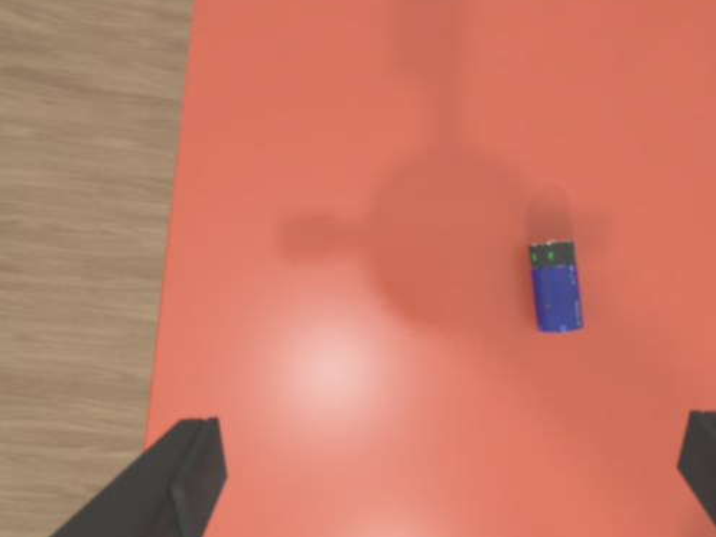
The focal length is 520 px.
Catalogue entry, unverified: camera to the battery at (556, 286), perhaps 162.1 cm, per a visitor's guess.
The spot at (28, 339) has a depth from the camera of 97.9 cm.
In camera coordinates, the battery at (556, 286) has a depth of 27.2 cm.
